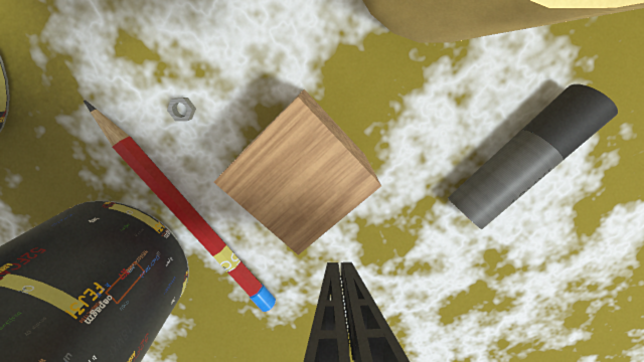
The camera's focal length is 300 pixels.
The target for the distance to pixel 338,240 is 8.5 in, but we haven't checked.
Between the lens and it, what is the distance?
6.3 in
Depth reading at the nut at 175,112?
5.2 in
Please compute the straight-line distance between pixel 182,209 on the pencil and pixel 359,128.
3.7 in
